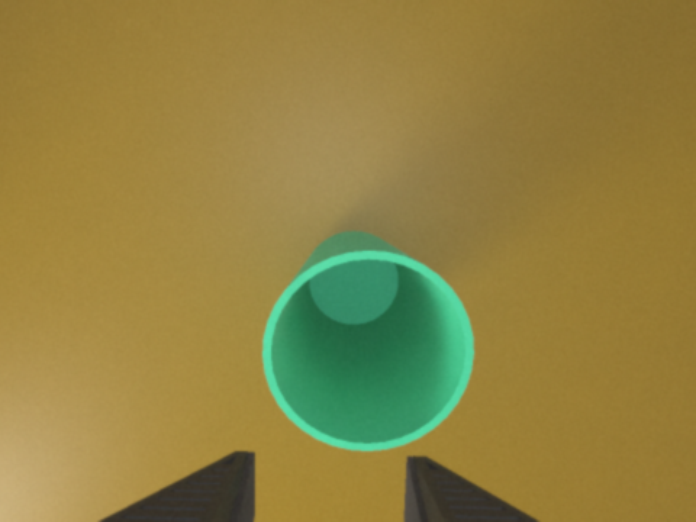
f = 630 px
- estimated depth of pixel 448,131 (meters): 0.322
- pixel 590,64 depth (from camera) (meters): 0.318
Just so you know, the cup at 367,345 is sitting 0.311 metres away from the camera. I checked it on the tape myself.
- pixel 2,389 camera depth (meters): 0.342
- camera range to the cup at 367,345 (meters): 0.311
